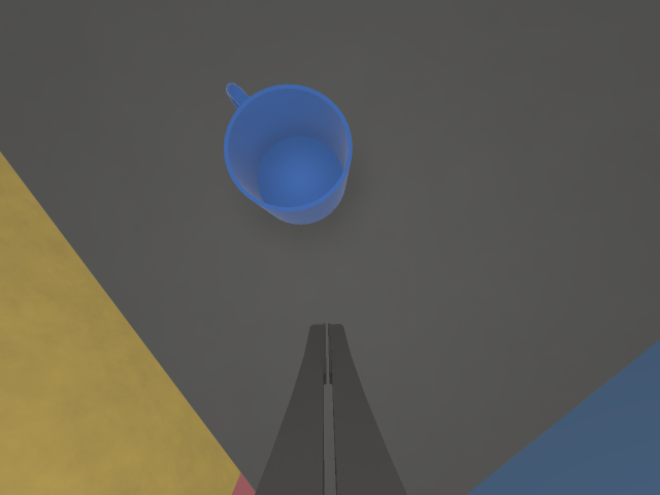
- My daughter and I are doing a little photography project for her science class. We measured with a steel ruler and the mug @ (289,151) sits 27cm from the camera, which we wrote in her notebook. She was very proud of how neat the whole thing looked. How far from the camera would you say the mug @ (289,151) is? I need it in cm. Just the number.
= 27
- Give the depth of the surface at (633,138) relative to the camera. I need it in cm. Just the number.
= 27.3
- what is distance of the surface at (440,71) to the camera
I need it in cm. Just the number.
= 27.6
